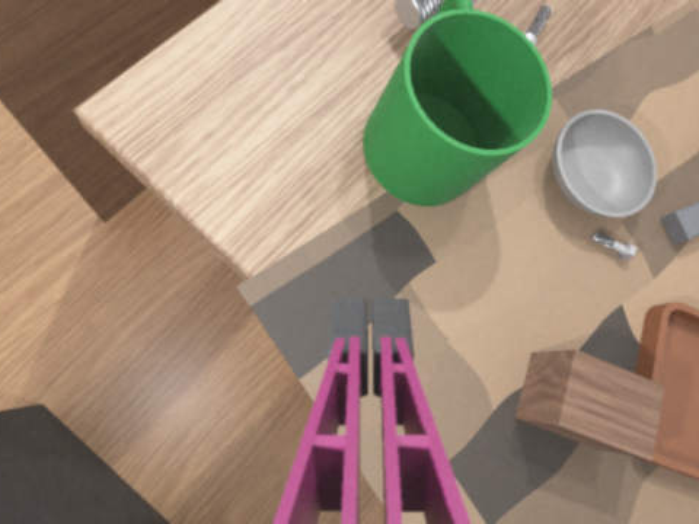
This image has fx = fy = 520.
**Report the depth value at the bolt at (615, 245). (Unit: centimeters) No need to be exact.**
39cm

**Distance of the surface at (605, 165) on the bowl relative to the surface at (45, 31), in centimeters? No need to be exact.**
54cm

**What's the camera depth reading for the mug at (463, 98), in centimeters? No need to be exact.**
37cm

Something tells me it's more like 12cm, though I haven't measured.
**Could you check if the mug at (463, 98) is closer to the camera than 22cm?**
no

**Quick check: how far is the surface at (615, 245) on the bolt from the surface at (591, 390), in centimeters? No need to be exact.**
13cm

